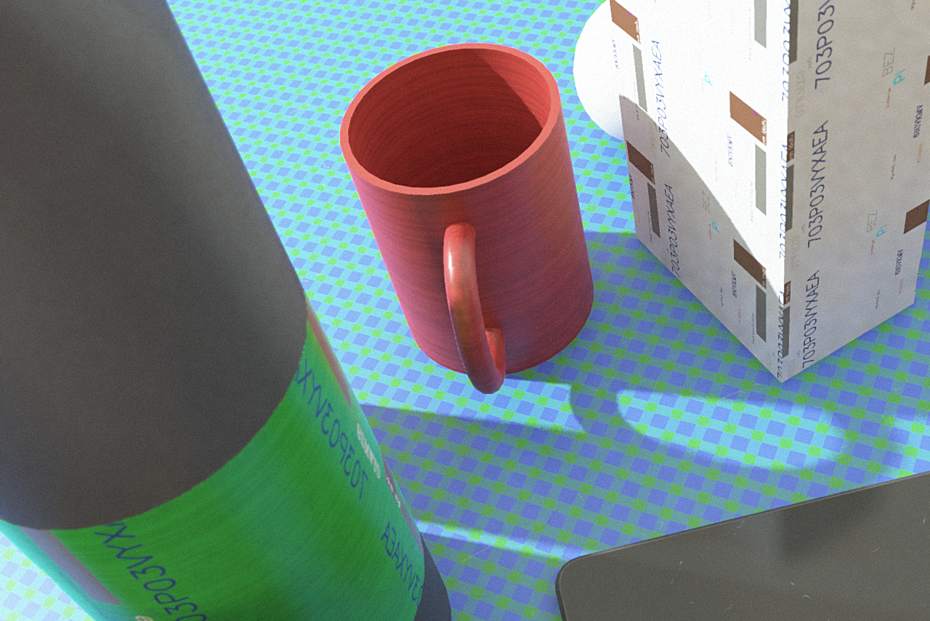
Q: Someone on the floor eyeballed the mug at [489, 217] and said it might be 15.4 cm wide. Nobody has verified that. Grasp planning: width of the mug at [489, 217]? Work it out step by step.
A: Distance: about 39.1 cm
Edge pixels: (380, 252), (574, 177)
Apparent size = sqrt((574 - 380)^2 + (252 - 177)^2) = 208 px
Focal length: about 1120 px
Physical size = distance * apparent size / focal length = 39.1 * 208 / 1120 = 7.3 cm
